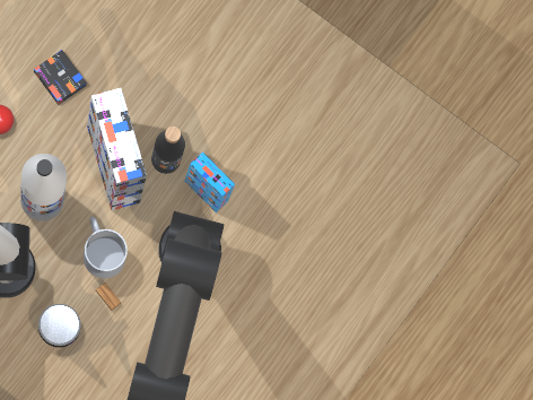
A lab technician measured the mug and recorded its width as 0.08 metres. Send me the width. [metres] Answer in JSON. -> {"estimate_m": 0.08}
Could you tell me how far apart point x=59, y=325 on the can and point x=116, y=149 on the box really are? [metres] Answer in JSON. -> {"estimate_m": 0.38}
